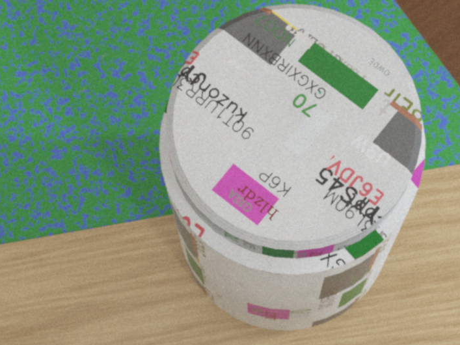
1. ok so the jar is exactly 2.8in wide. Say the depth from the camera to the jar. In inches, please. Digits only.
13.8
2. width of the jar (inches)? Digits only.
2.8
